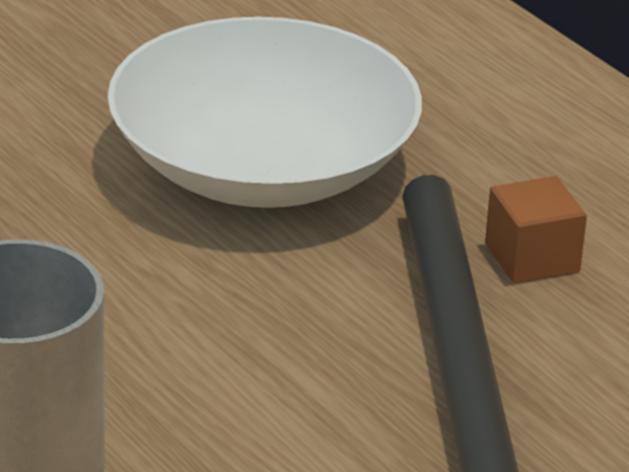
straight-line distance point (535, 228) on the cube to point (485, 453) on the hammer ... 6.5 inches
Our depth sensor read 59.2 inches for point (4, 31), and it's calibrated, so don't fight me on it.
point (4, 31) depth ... 59.2 inches
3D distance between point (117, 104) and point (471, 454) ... 11.8 inches
